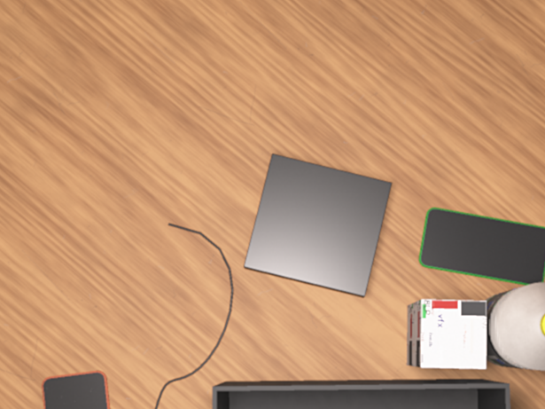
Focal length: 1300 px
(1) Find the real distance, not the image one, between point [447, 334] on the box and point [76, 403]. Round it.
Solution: approximately 0.5 meters
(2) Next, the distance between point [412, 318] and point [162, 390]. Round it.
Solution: approximately 0.3 meters
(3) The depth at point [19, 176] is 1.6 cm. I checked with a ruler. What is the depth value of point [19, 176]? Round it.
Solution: About 1.6 meters, going by the photo. Is 1.6 cm a typo?
